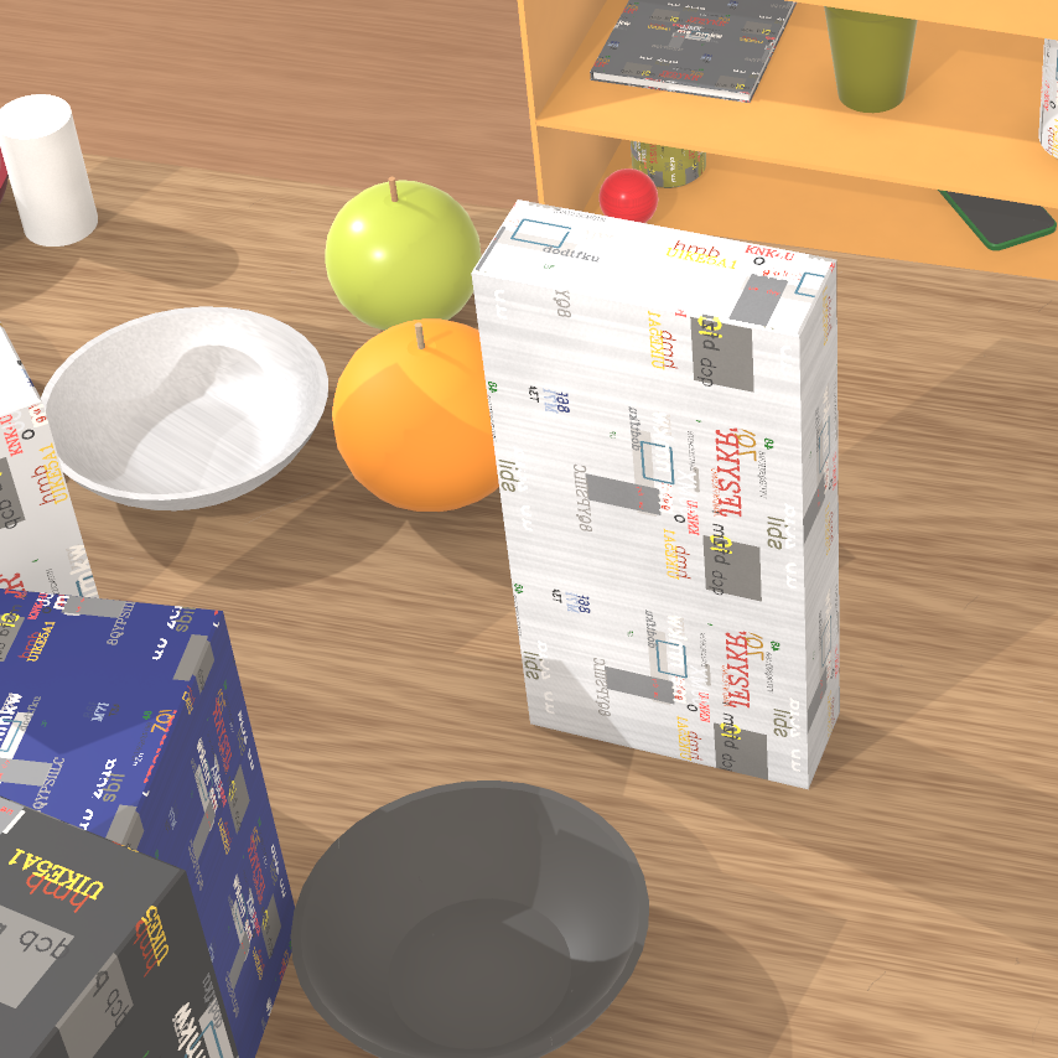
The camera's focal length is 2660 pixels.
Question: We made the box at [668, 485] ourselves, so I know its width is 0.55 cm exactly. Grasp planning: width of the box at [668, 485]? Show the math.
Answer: 0.55 cm can't be right, so I'll go by the picture.
Depth ≈ 81.3 cm
Opposite edges: (501, 495), (838, 493)
Size in the image = √((838 − 501)² + (495 − 493)²) = 337 px
Real size = depth × size in the image / focal length = 81.3 × 337 / 2660 = 10.3 cm
